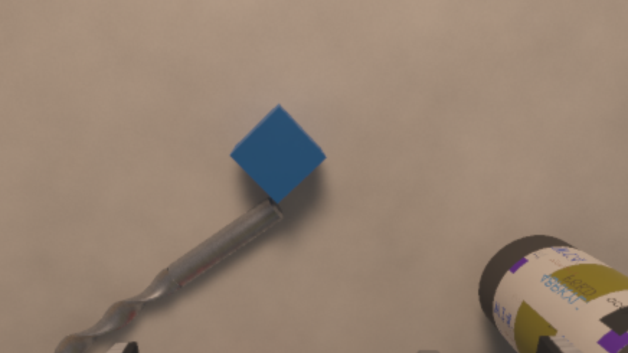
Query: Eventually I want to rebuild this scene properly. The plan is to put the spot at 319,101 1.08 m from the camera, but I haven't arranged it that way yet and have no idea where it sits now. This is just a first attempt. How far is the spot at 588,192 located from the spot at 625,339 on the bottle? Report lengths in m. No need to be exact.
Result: Straight line: 0.09 m.
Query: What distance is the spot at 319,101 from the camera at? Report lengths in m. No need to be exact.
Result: Around 0.19 m.
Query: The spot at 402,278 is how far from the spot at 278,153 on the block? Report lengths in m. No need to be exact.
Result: It comes to 0.09 m.
